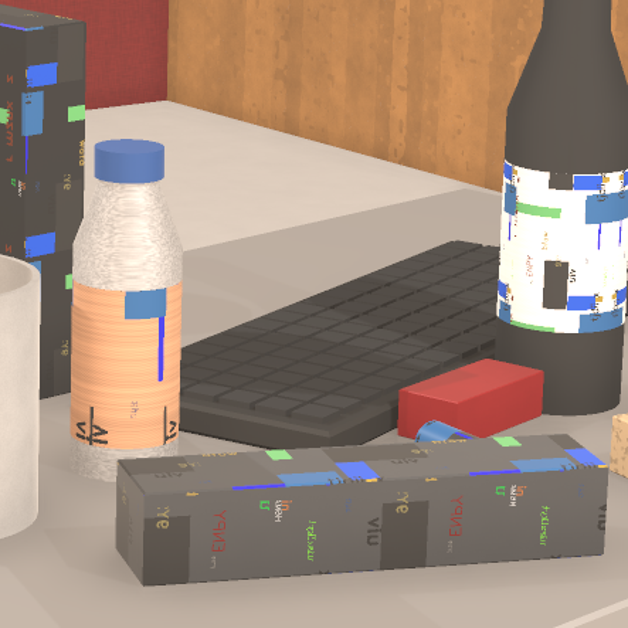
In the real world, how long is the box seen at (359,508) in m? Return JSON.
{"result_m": 0.2}
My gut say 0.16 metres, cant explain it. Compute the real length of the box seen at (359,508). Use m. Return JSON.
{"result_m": 0.2}
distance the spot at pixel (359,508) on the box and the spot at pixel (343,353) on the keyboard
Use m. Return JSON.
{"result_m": 0.26}
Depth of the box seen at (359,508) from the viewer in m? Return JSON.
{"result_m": 1.23}
